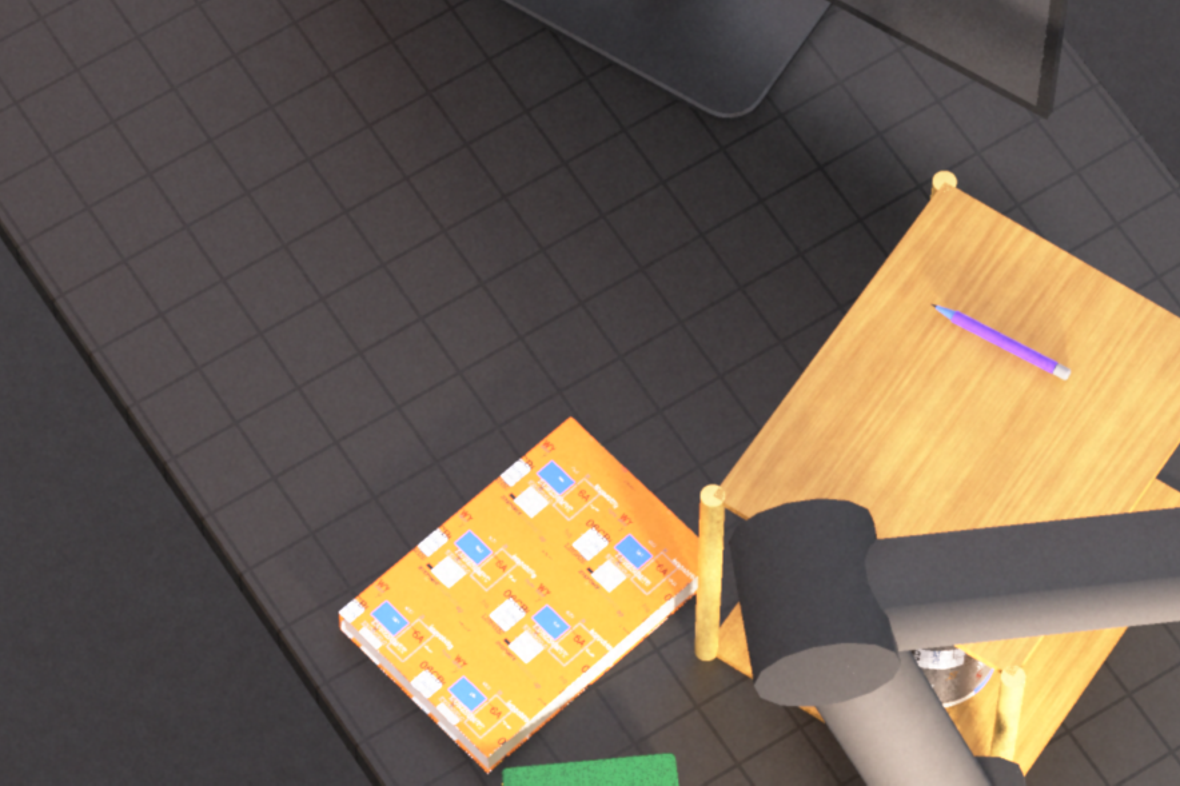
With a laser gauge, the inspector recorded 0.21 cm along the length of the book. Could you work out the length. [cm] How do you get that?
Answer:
0.21 cm can't be right, so I'll go by the picture.
Distance from the camera: about 400.5 cm
Endpoints: (409, 696), (647, 490)
Size in the image = sqrt((647 - 409)^2 + (696 - 490)^2) = 315 px
Focal length: about 6110 px
Actual size = distance from the camera * size in the image / focal length = 400.5 * 315 / 6110 = 20.6 cm
